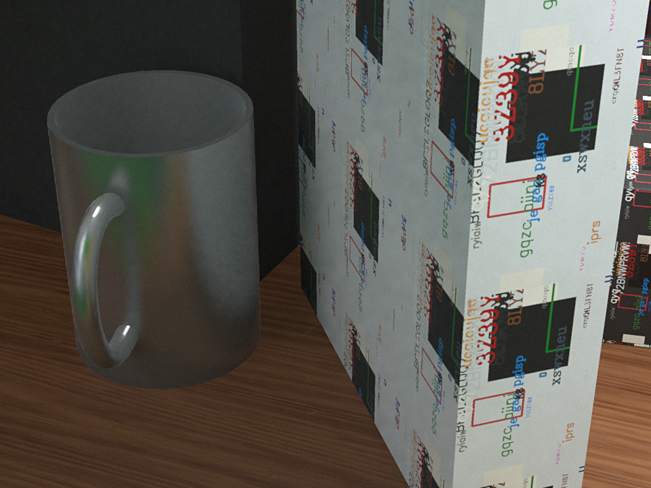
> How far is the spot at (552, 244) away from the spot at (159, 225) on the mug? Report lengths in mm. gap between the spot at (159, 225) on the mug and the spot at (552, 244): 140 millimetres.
140 millimetres
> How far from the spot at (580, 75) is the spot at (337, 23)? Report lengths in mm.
113 millimetres
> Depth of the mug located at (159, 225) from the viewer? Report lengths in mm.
398 millimetres
